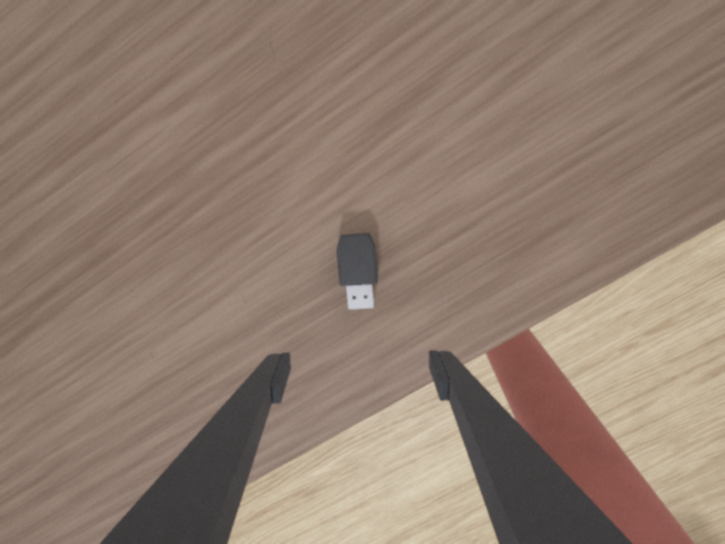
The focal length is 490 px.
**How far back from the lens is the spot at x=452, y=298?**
Approximately 9.2 inches.

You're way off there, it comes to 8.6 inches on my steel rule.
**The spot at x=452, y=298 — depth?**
I'll go with the given 8.6 inches.

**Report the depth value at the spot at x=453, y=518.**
47.3 inches.

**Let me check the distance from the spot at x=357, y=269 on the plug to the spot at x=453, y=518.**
Straight line: 46.6 inches.

